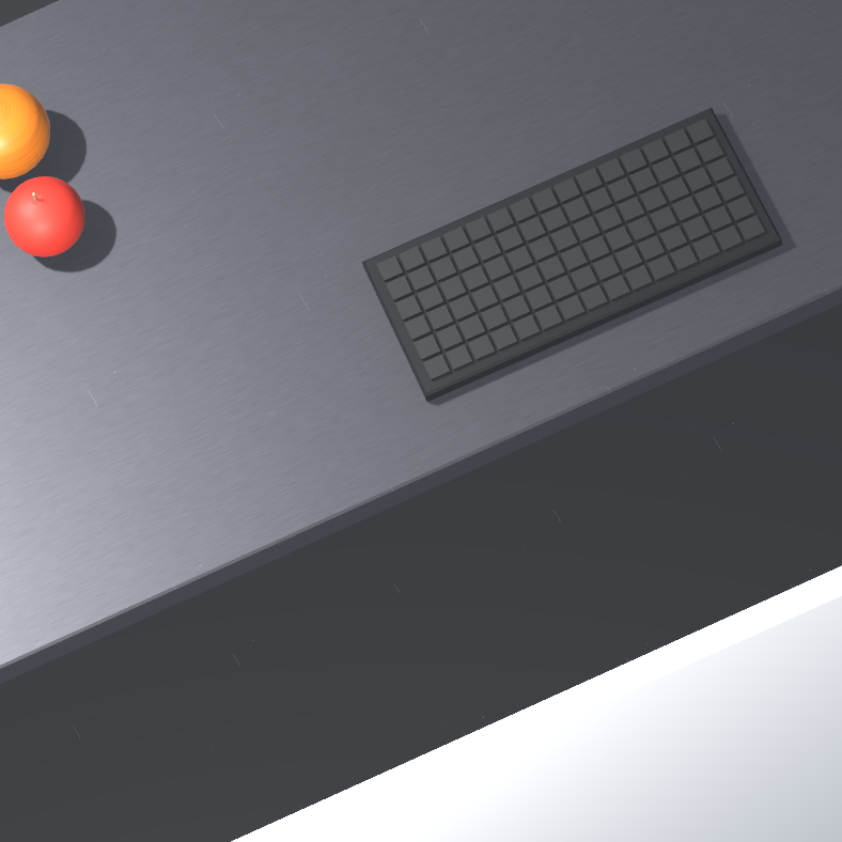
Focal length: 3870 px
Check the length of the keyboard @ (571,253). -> 0.3 m
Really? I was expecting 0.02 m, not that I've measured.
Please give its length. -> 0.3 m
